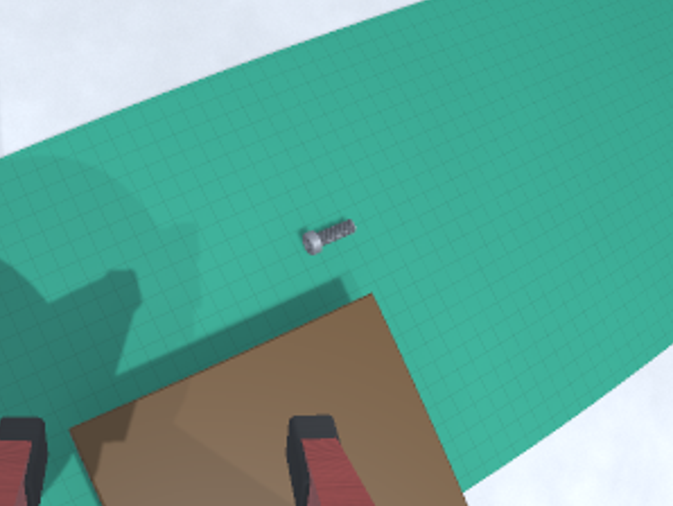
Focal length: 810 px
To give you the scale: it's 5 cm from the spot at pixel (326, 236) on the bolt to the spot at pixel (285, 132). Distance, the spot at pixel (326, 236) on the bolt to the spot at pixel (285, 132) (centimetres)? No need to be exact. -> 5 cm
